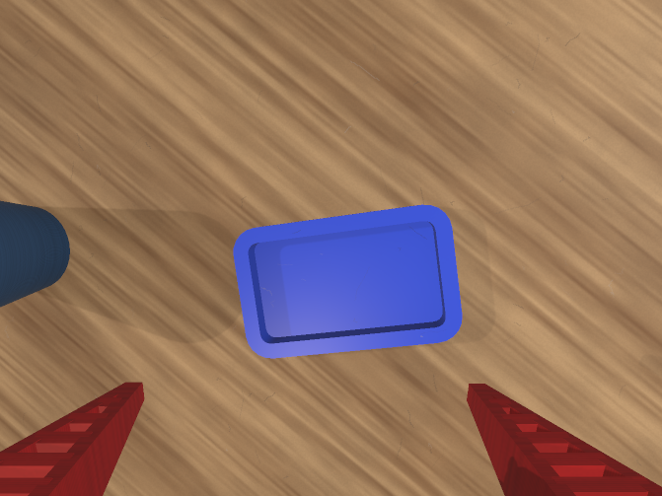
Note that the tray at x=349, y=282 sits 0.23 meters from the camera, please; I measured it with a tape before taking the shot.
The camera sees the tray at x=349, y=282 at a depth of 0.23 meters.
